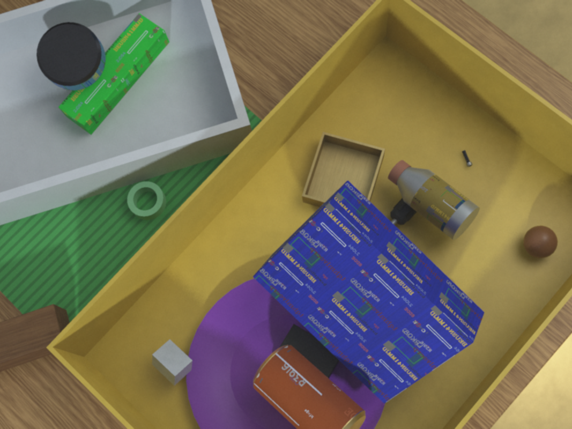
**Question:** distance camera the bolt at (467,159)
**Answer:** 1054 mm.

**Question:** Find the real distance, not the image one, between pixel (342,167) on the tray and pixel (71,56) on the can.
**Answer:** 384 mm.

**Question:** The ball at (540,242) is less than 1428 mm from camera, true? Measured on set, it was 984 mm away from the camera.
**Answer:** Yes.

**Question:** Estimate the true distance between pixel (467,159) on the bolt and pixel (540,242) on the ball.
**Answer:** 146 mm.

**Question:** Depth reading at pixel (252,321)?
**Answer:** 1015 mm.

